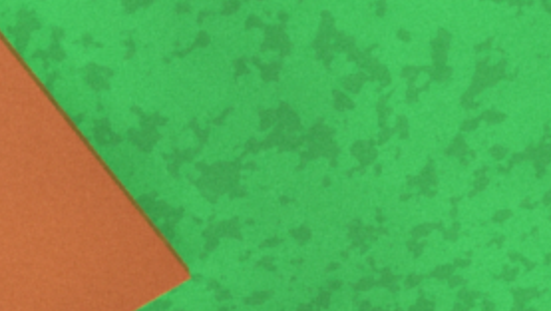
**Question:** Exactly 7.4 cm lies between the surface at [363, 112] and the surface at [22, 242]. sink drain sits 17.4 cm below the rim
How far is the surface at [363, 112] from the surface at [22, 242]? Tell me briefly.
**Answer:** It's 7.4 cm.

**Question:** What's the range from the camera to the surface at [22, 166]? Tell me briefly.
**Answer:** The camera is 19.2 cm from the surface at [22, 166].

